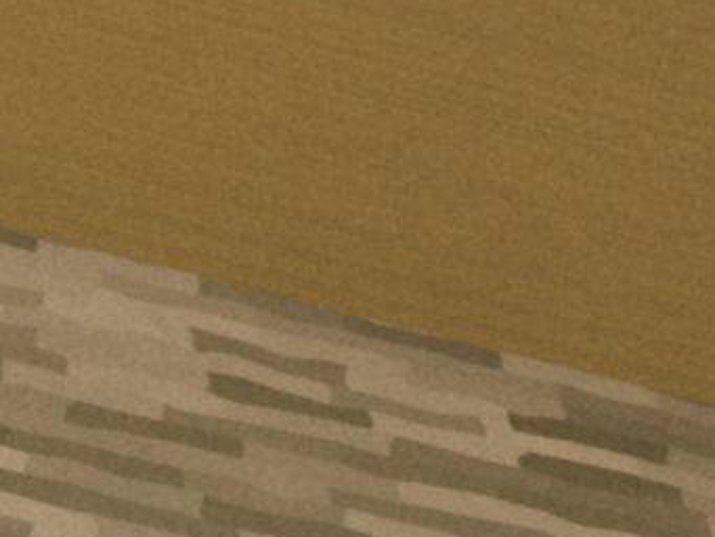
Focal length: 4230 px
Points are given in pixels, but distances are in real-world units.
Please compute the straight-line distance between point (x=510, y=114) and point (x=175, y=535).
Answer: 0.36 m
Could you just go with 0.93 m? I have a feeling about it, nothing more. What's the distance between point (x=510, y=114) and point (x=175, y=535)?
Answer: 0.36 m
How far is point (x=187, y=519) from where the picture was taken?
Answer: 1.86 m
